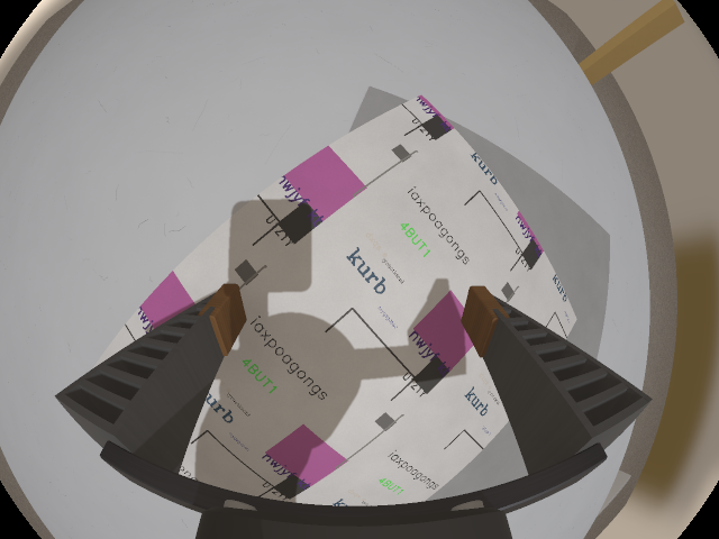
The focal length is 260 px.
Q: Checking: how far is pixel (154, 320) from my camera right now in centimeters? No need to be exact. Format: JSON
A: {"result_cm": 10}
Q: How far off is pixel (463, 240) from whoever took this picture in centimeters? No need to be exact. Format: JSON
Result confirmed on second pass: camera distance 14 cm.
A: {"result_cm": 14}
